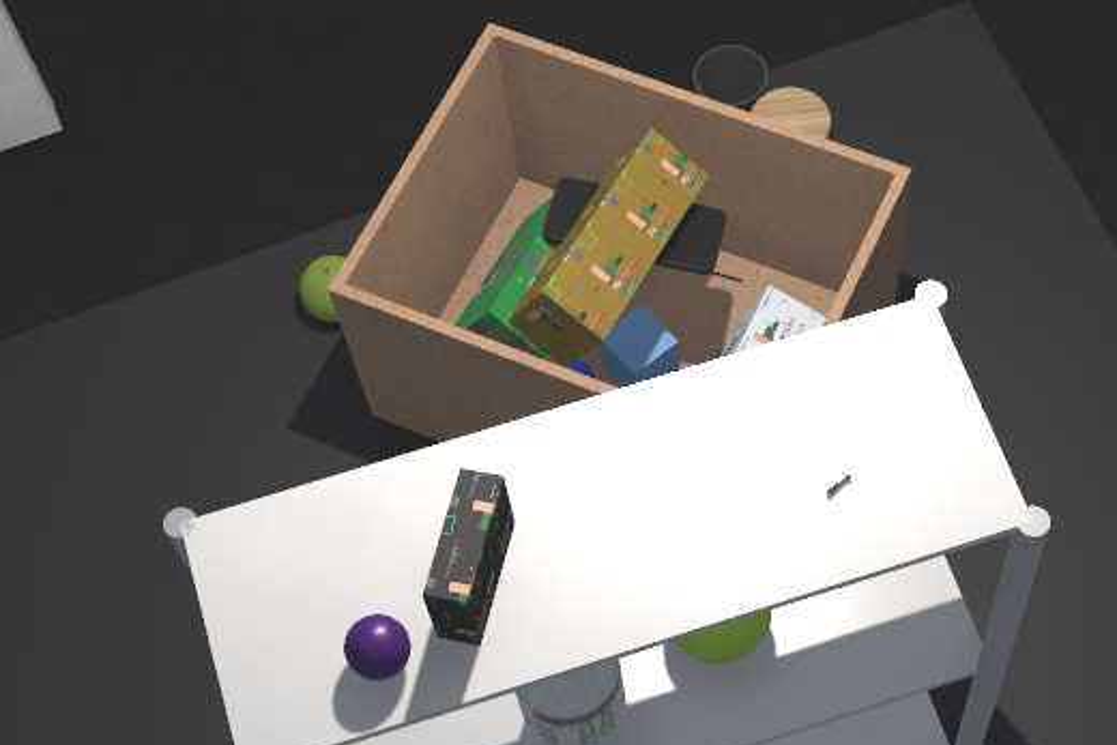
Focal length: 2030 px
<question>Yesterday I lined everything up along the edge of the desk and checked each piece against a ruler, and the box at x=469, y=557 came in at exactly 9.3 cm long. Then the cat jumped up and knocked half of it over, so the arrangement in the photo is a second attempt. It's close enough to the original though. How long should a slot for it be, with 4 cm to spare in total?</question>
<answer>13.3 cm</answer>
